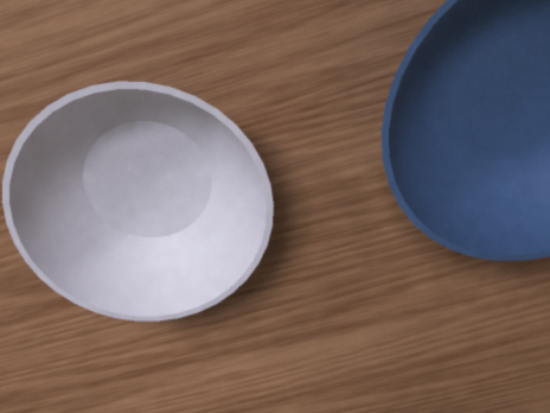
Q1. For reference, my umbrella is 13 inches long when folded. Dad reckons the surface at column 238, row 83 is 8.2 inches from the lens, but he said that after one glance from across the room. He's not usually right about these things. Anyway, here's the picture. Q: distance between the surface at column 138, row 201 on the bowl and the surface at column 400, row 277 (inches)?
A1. 5.8

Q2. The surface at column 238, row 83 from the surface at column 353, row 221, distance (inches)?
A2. 3.7

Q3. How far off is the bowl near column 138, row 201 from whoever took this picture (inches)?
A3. 11.8

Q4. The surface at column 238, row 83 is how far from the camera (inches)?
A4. 11.1

